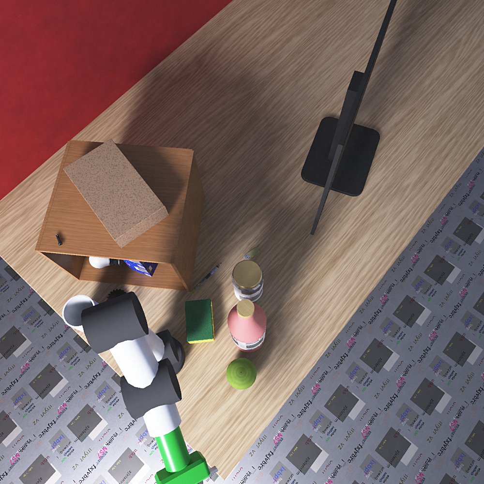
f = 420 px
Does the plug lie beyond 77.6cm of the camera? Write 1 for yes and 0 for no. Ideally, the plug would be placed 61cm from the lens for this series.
1
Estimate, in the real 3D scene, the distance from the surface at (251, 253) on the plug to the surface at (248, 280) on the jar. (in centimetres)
16.7cm
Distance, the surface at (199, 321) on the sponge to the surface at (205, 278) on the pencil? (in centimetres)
11.5cm
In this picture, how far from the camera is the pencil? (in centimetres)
104cm
